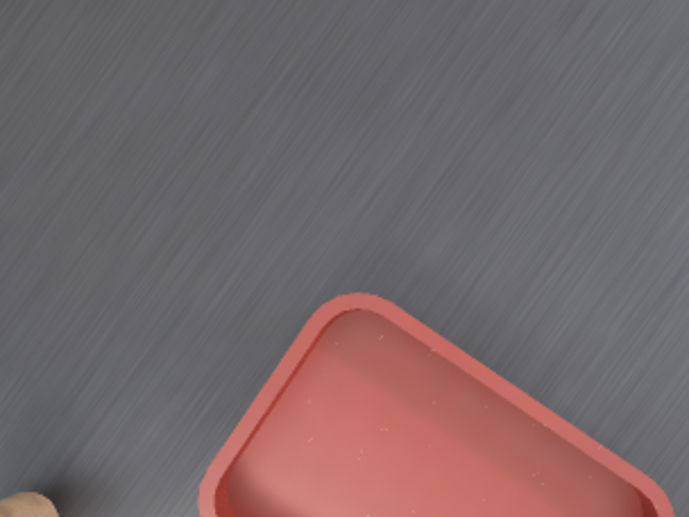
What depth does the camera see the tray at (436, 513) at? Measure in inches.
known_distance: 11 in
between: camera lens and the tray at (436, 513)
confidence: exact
11

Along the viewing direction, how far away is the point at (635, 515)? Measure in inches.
10.6

